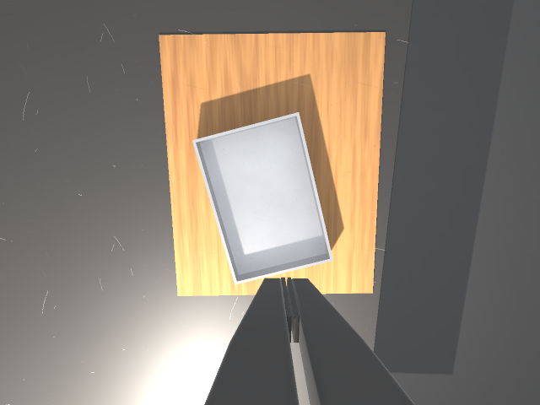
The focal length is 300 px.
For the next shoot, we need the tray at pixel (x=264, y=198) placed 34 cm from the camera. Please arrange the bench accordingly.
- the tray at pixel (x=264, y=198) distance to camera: 35.2 cm
